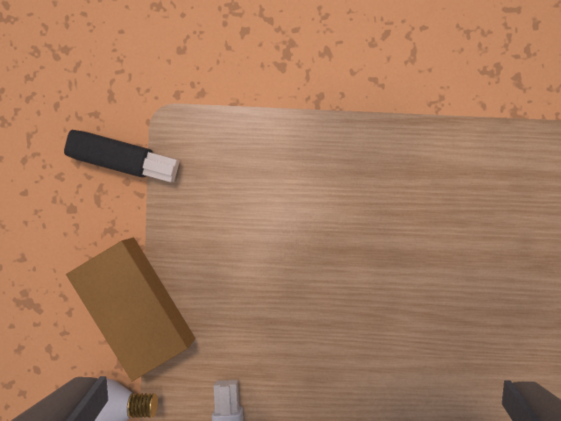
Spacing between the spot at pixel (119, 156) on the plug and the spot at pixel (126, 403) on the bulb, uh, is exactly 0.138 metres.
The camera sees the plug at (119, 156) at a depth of 0.284 metres.
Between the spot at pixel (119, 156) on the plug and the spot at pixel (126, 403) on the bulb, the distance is 0.138 metres.
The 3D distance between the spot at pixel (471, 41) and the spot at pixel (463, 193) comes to 0.088 metres.
